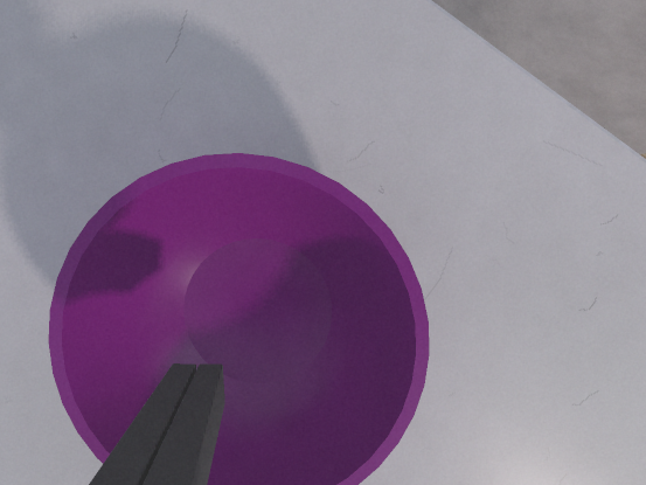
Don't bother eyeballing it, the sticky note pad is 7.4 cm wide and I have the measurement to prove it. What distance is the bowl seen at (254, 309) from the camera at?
12.1 cm
